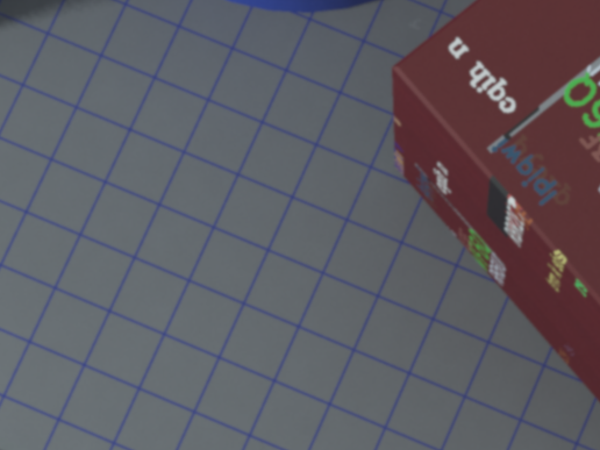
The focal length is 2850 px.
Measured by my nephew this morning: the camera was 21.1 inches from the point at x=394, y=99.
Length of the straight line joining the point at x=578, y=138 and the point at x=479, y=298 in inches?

2.7 inches

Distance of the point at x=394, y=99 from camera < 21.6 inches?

Yes.

